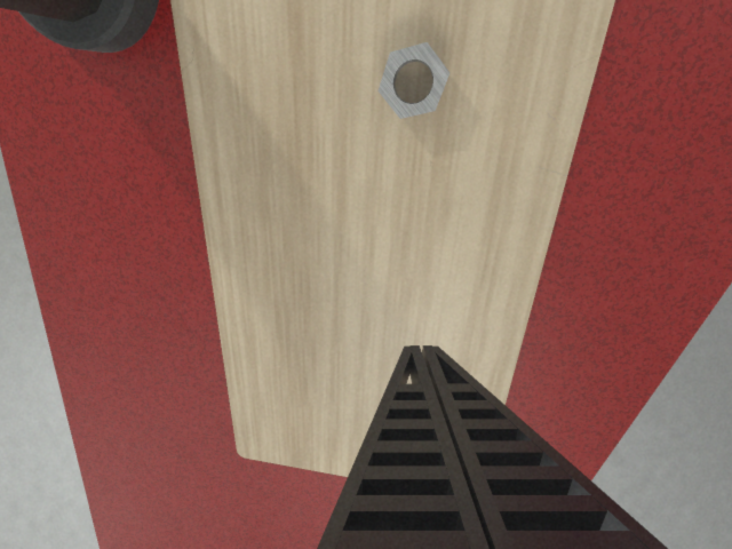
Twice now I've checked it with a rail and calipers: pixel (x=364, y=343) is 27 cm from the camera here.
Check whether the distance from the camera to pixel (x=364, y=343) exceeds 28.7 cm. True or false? false
